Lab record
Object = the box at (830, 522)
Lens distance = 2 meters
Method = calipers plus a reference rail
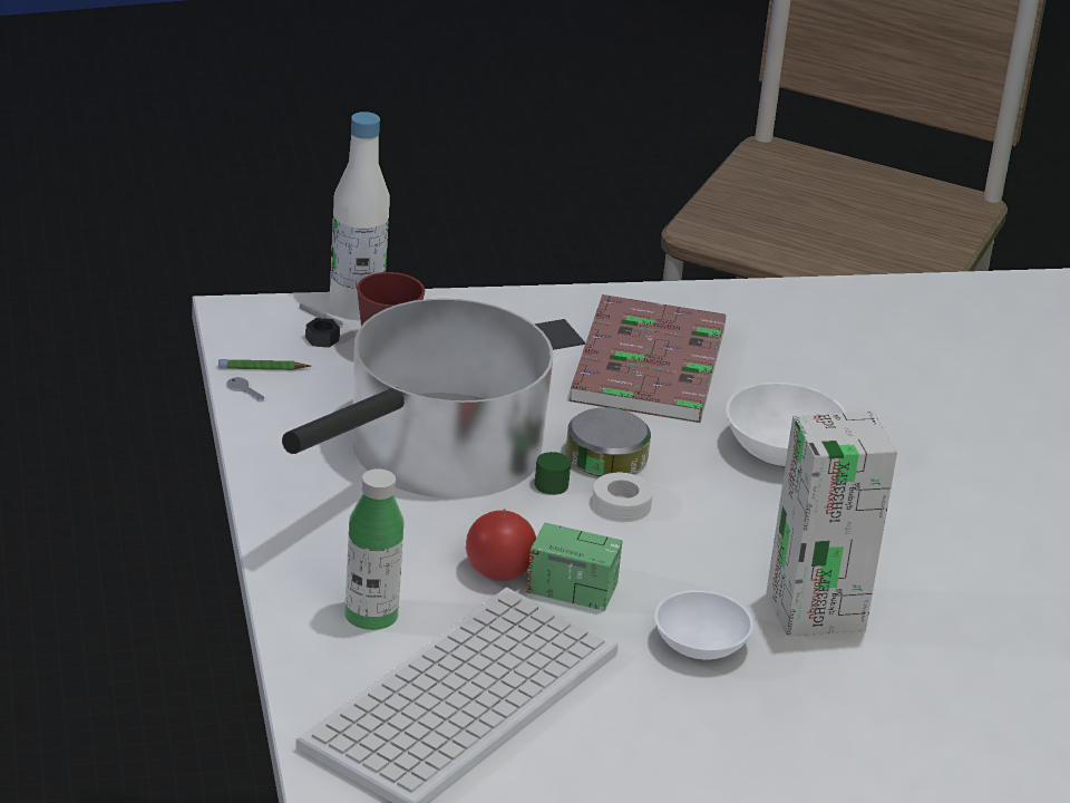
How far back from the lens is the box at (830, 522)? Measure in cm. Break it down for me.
Depth = 200.0 cm (given)
So the depth is 200.0 cm.
